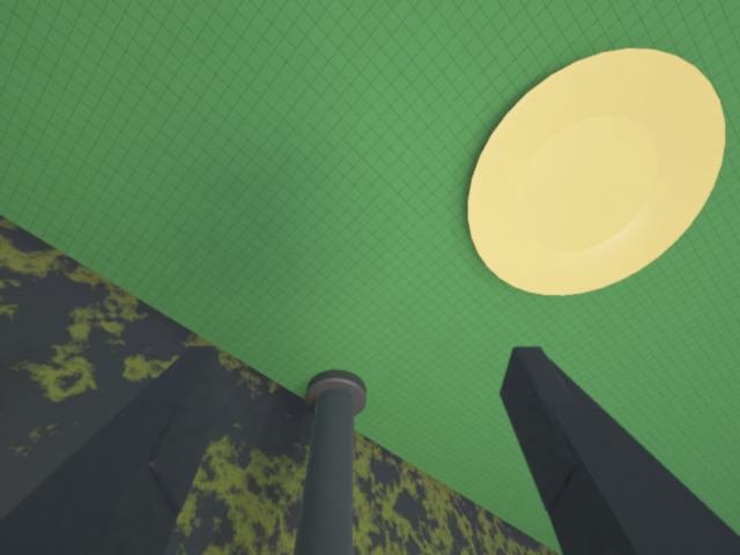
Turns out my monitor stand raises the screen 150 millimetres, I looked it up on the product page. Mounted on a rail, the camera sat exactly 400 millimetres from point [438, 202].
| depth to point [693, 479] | 687 millimetres |
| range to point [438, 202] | 400 millimetres |
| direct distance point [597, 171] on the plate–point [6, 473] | 633 millimetres |
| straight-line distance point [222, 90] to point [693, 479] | 1018 millimetres |
